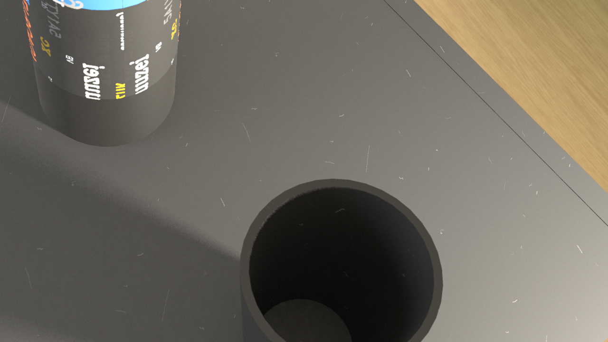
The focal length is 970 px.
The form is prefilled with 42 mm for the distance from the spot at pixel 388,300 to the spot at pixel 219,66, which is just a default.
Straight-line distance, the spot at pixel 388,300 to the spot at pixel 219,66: 151 mm.
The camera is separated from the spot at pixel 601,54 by 1844 mm.
